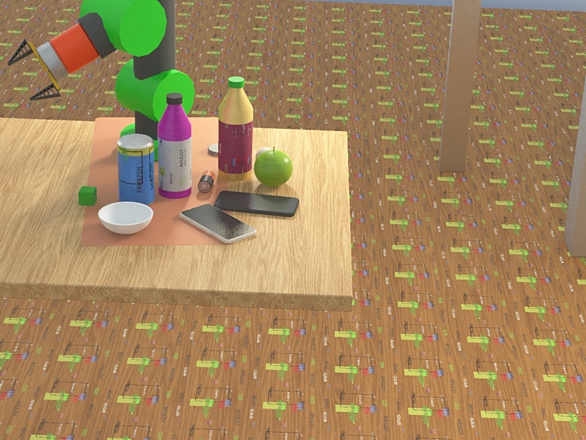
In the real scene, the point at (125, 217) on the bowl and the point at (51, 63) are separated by 30cm, point to point.
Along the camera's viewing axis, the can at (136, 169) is 239cm out.
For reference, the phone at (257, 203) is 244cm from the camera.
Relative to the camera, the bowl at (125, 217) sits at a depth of 237cm.
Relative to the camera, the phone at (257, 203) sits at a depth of 244cm.
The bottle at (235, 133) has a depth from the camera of 251cm.
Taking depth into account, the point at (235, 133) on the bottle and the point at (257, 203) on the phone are 15cm apart.
